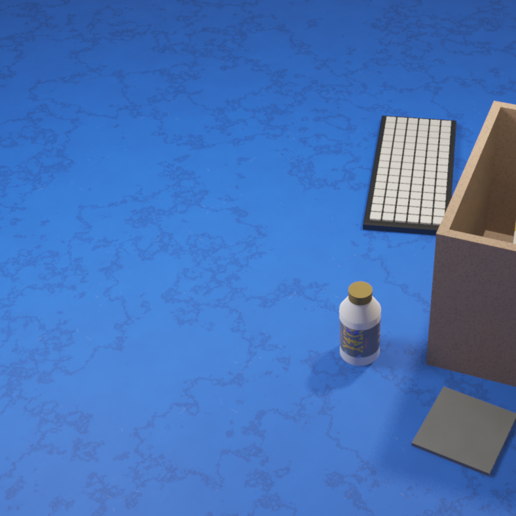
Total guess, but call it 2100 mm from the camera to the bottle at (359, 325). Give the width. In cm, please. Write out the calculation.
Depth ≈ 116.5 cm
Endpoints: (339, 323), (380, 323)
Apparent span = 380 - 339 = 41 px
Focal length ≈ 940 px
Real span = depth · apparent span / focal length = 116.5 · 41 / 940 = 5.1 cm
